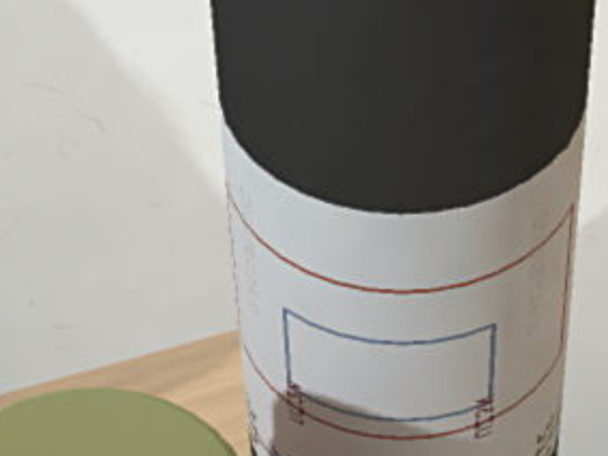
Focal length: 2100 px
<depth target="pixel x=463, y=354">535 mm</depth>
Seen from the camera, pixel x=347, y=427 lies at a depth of 559 mm.
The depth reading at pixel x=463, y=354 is 535 mm.
